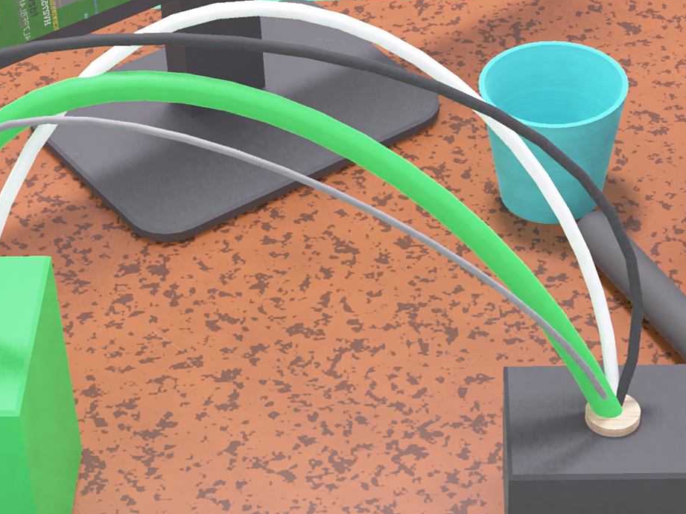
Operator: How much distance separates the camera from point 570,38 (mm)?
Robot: roughly 1441 millimeters
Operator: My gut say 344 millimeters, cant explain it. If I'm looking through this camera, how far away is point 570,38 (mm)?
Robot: roughly 1441 millimeters
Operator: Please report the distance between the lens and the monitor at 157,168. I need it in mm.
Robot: roughly 1333 millimeters
